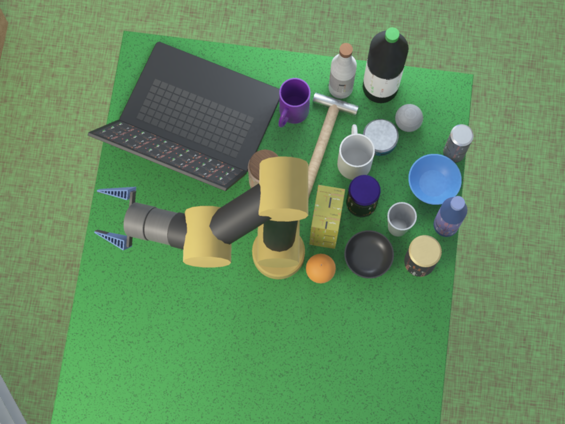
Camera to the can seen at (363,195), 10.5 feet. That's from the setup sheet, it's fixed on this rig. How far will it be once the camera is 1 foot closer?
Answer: 9.5 feet
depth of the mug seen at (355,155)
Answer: 11 feet
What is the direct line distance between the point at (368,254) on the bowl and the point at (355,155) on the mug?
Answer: 1 foot
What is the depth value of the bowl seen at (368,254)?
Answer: 10.8 feet
